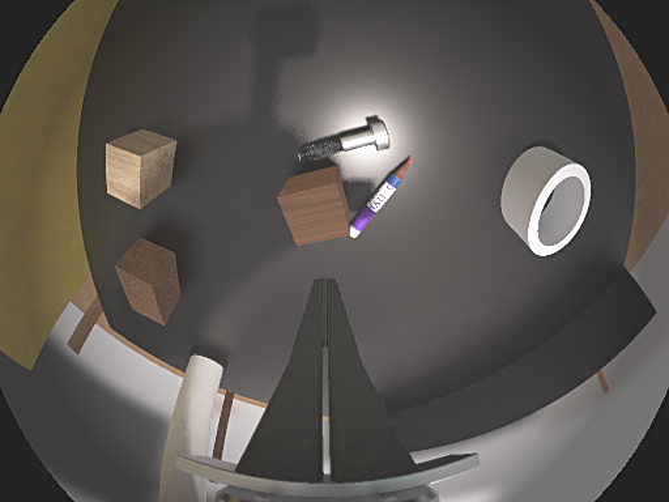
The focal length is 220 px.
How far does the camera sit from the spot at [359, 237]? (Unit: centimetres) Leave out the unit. 21
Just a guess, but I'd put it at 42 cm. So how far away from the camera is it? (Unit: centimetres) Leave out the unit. 21
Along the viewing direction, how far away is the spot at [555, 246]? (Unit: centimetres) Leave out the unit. 15.1
